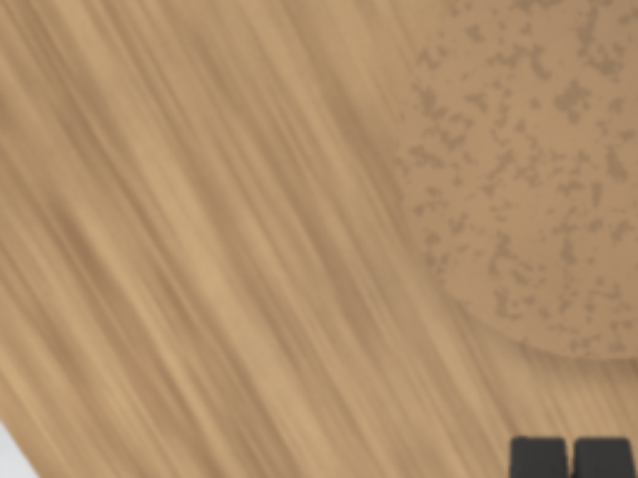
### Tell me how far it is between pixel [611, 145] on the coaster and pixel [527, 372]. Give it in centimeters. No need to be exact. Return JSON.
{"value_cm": 5}

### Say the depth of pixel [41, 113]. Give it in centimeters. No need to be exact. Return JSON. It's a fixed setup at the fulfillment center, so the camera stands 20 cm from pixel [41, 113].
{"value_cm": 20}

